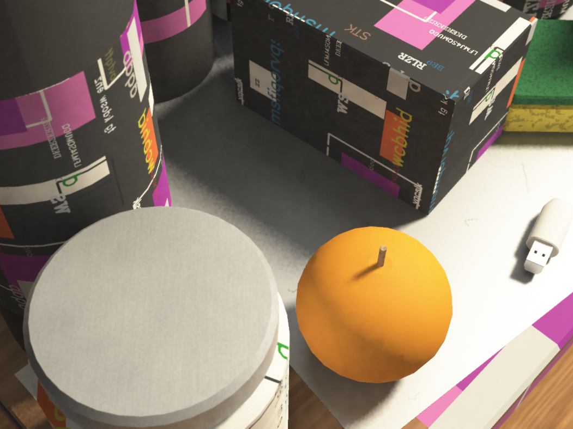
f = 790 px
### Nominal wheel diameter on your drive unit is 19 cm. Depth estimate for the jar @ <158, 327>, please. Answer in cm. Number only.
21.1

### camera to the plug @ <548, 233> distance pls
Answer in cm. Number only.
34.4

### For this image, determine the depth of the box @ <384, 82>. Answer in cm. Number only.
32.4

